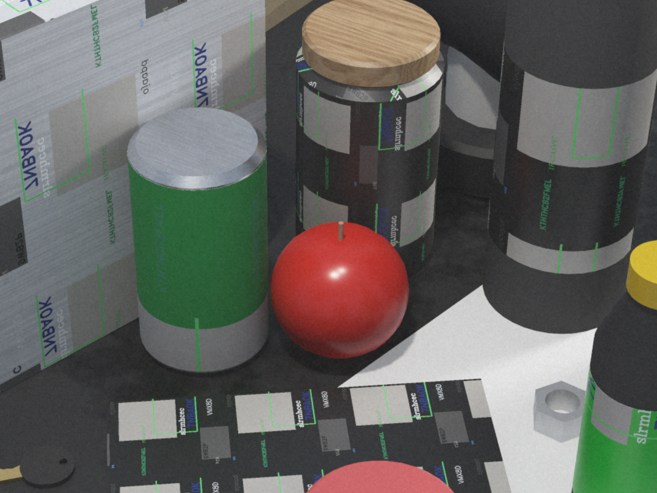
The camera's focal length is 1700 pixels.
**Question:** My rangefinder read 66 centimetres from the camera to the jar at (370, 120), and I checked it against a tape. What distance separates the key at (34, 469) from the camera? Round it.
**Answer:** In camera coordinates, the key at (34, 469) has a depth of 62 centimetres.

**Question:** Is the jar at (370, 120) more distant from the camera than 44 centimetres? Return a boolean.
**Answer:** True

